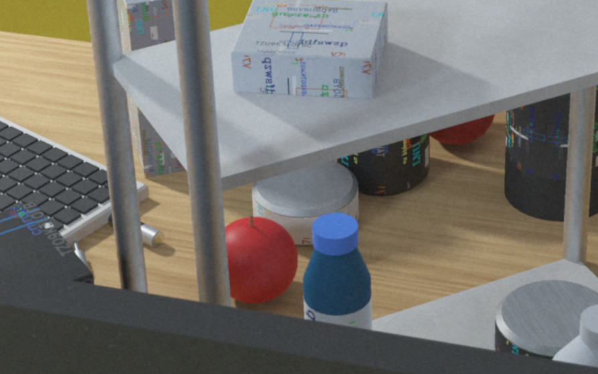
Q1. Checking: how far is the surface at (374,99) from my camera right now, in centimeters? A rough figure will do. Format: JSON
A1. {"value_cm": 102}

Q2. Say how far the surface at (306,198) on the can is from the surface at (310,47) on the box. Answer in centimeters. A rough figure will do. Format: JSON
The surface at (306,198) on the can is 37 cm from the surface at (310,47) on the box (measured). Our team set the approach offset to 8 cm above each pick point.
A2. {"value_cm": 37}

